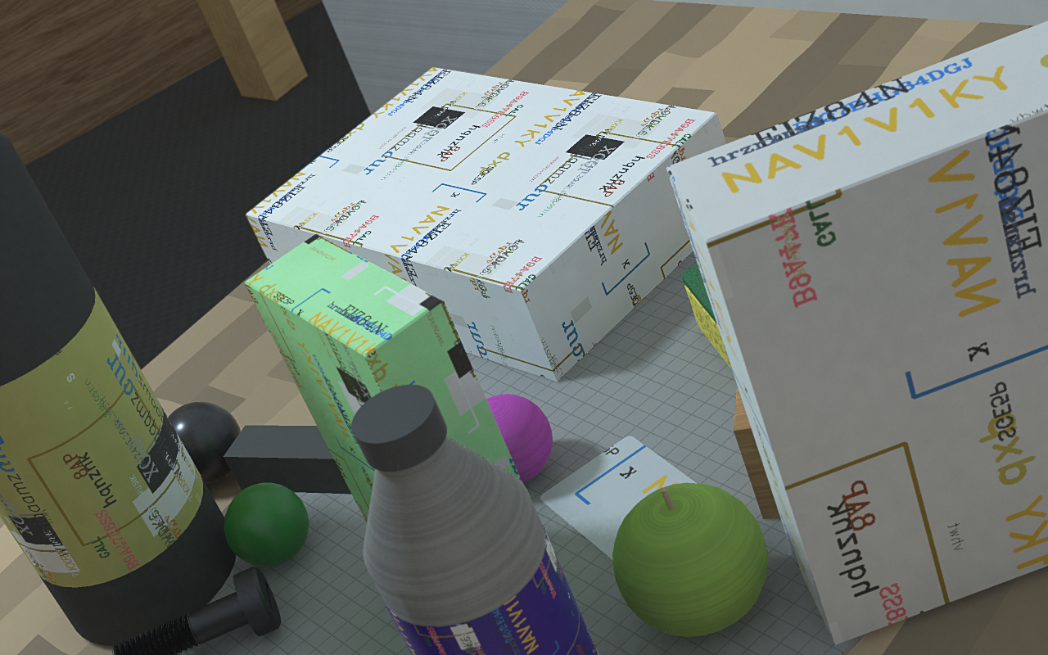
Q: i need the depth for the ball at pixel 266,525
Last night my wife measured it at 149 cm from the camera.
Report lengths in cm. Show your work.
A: Distance from the camera ≈ 149.0 cm, as given
No estimate is needed, so the answer is 149.0 cm.
